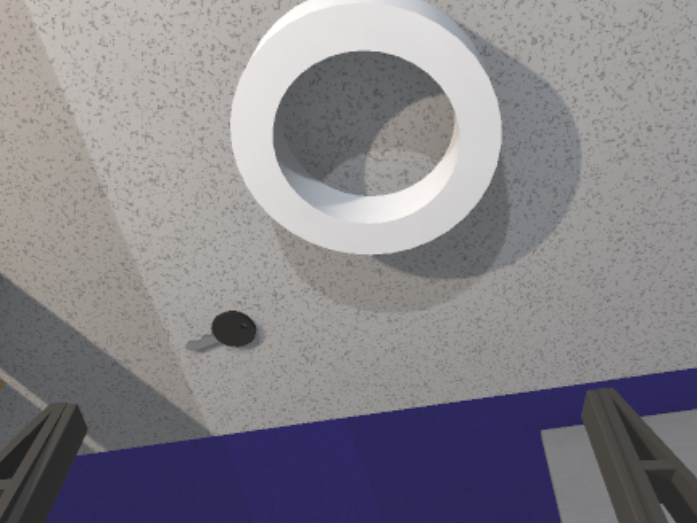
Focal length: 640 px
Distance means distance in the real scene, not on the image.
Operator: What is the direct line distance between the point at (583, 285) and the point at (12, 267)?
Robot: That's roughly 0.294 m.
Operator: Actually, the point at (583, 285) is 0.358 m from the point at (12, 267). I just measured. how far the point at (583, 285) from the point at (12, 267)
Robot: That's given as 0.358 m.
